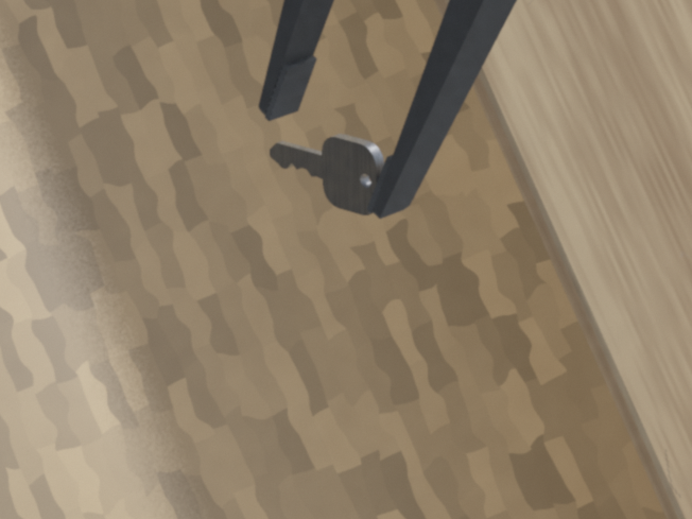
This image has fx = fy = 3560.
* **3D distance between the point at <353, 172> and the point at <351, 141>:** 1cm.
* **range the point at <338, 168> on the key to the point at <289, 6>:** 5cm.
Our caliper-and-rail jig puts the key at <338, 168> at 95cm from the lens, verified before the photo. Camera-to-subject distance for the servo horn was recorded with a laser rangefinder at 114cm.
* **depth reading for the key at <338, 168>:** 95cm.
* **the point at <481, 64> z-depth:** 91cm.
